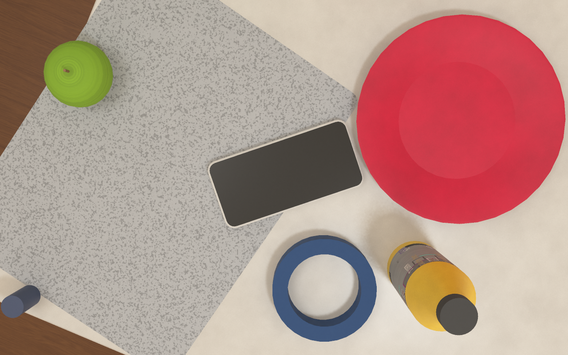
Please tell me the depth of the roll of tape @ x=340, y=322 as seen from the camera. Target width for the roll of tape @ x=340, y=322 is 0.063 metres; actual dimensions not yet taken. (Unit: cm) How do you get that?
Physical span ~ 10.7 cm
Edge pixels: (272, 288), (376, 288)
Apparent span = 376 - 272 = 104 px
Focal length ~ 620 px
Distance = focal length * physical span / apparent span = 620 * 10.7 / 104 = 63.8 cm
